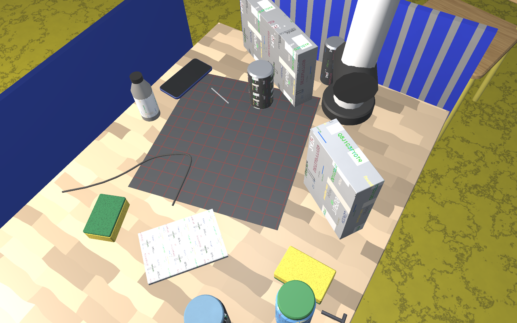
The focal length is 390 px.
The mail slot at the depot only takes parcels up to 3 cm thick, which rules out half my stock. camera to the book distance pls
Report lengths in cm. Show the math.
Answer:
Physical size ≈ 17.0 cm
Opposite edges: (143, 259), (220, 233)
Size in pixels = √((220 − 143)² + (259 − 233)²) = 81 px
Distance = focal length × physical size / size in pixels = 390 × 17.0 / 81 = 81.9 cm
